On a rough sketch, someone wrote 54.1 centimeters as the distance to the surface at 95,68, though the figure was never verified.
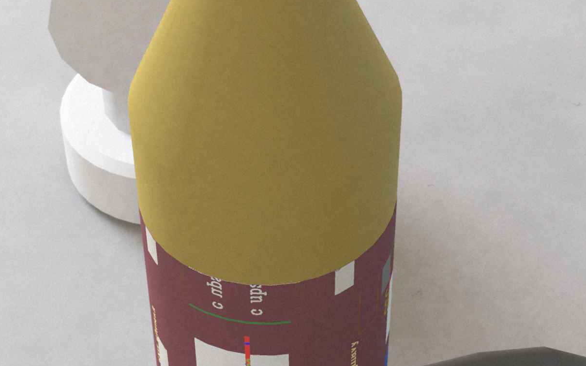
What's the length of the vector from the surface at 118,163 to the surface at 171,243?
20 centimeters.
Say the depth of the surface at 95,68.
59.4 centimeters.
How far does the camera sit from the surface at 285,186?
40.1 centimeters.
